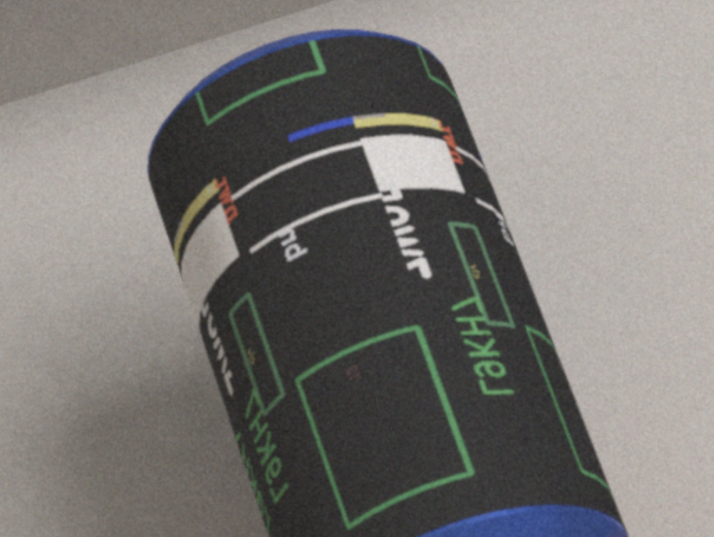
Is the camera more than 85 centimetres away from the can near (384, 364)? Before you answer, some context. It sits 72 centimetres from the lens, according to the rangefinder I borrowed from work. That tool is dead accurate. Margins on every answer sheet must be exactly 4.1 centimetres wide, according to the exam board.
No

